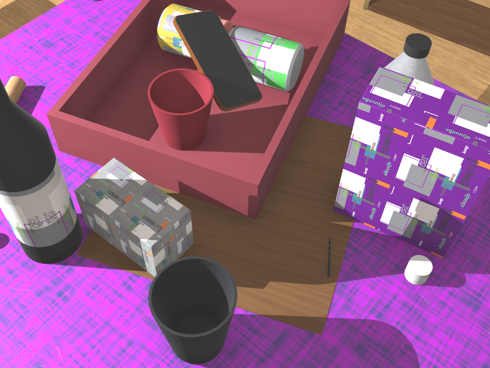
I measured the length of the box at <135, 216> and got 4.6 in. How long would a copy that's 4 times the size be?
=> 18.4 in.
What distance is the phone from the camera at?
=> 26.8 in.
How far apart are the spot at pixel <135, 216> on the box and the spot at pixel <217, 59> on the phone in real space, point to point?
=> 8.8 in.
